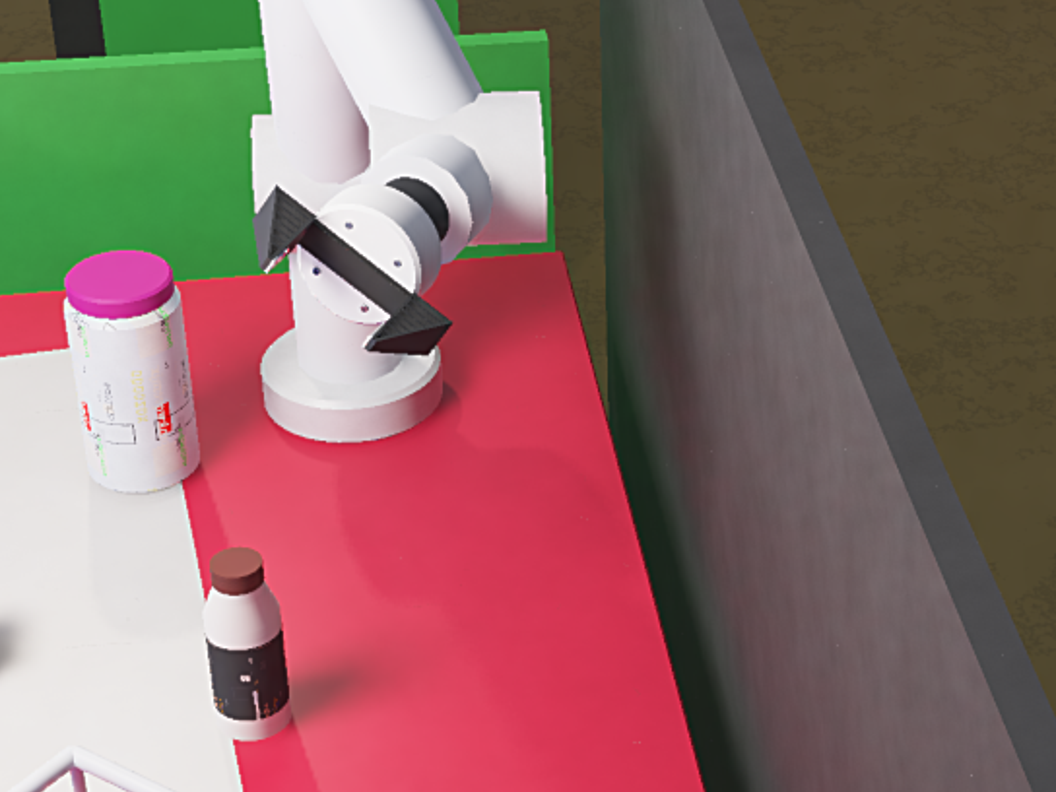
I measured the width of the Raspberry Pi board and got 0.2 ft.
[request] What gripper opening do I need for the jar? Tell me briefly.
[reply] 0.2 ft
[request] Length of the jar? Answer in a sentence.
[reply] I'd put the jar at 0.5 ft.
